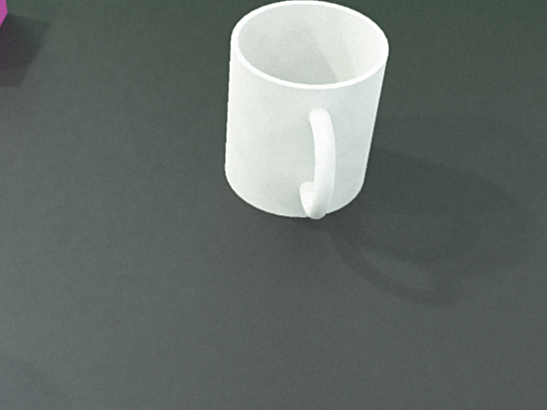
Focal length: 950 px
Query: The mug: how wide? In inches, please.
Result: 3.1
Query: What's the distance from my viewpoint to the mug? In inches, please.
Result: 19.3
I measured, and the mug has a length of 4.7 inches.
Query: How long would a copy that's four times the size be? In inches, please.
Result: 18.8
